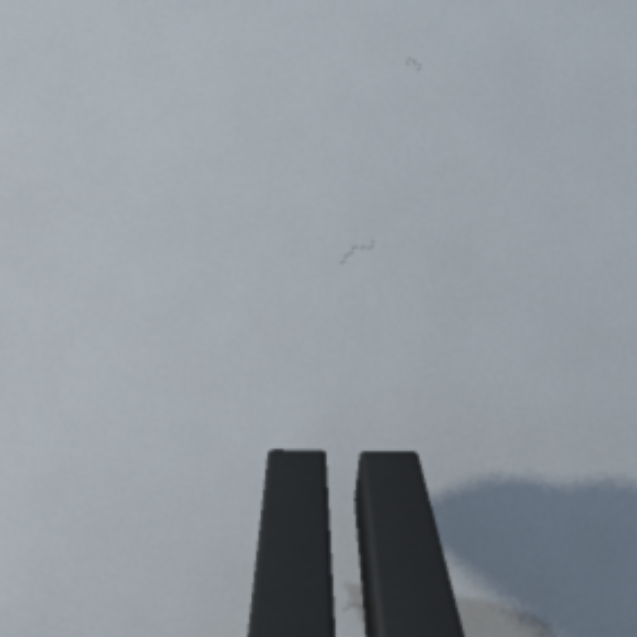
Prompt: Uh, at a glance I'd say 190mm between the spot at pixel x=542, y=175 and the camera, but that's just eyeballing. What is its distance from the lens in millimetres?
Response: 150

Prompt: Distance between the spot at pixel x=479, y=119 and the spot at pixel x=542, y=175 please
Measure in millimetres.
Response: 15

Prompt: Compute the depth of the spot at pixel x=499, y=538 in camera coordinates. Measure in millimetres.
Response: 137

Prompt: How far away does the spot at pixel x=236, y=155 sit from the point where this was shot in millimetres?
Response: 141

